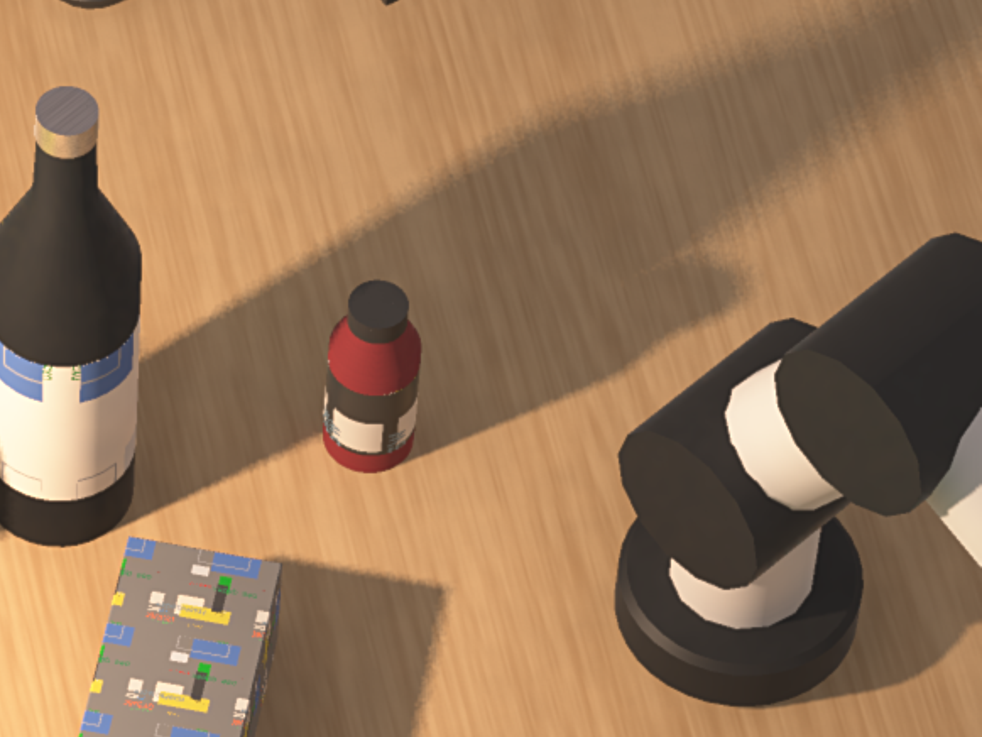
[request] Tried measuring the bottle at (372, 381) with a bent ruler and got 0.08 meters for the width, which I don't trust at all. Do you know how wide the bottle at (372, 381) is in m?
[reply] 0.05 meters.
